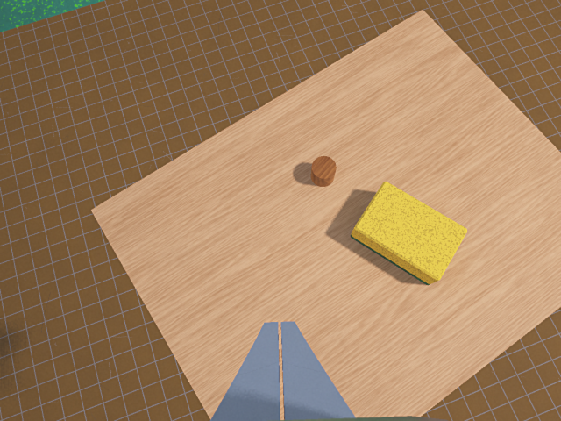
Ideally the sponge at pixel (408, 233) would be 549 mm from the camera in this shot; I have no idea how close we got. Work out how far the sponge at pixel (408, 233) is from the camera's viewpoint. roughly 428 mm
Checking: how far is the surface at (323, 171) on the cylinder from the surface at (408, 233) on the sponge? roughly 106 mm
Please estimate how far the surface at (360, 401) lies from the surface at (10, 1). roughly 1761 mm
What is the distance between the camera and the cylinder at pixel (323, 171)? roughly 461 mm
